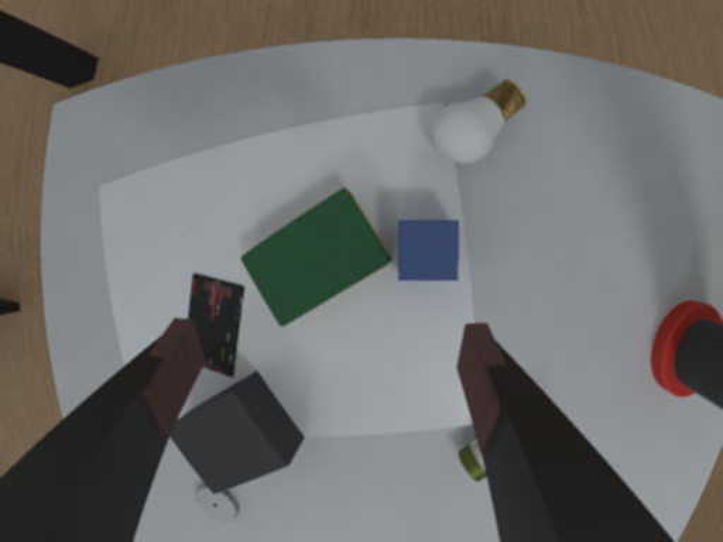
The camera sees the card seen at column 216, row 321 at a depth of 30.5 cm.
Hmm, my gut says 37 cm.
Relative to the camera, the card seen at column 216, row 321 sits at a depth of 30.5 cm.
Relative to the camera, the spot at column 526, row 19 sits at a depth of 89.2 cm.
